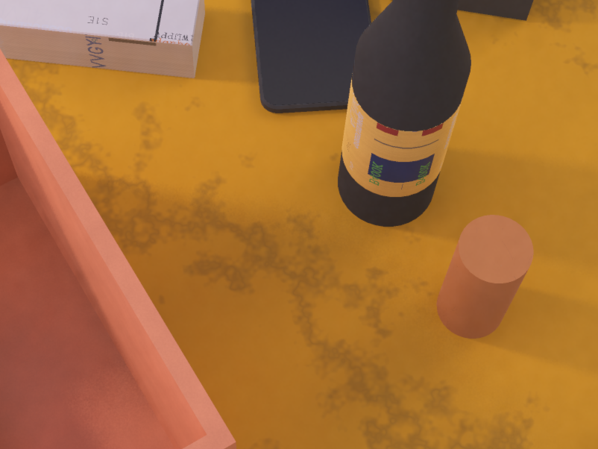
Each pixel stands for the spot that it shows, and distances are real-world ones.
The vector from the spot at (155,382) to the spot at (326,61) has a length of 27 centimetres.
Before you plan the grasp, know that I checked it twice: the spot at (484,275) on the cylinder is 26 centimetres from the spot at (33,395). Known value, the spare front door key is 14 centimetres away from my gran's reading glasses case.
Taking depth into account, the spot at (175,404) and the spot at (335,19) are 33 centimetres apart.
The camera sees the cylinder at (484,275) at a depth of 64 centimetres.
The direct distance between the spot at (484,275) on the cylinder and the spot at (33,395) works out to 26 centimetres.
